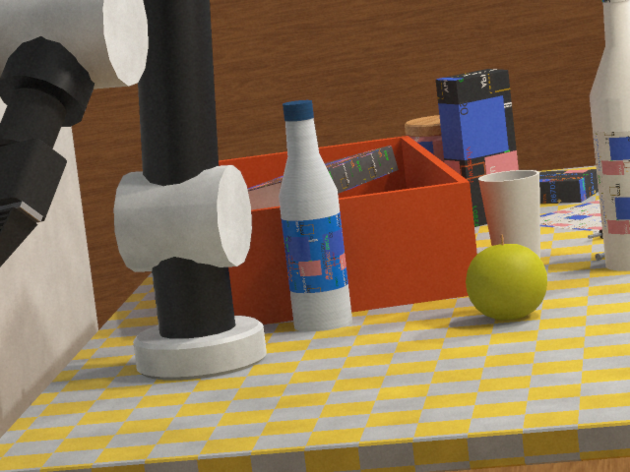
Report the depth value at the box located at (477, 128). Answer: roughly 305 cm
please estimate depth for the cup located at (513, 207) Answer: roughly 269 cm
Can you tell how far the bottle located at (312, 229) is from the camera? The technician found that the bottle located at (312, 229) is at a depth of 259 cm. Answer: 259 cm
